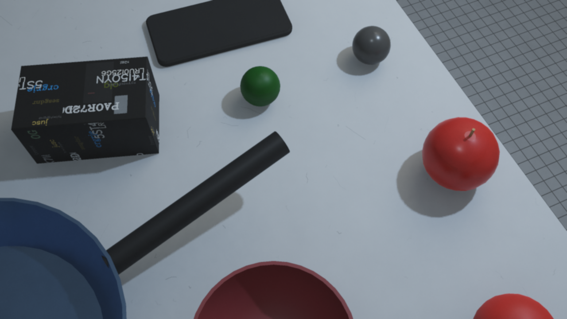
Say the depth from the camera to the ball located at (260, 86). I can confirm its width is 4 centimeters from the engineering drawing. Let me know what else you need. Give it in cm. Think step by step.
Actual size ≈ 4.0 cm, as given
Edges: (240, 86), (280, 86)
Size in pixels = 280 - 240 = 40 px
Focal length ≈ 570 px
Depth = focal length * actual size / size in pixels = 570 * 4.0 / 40 = 57.0 cm
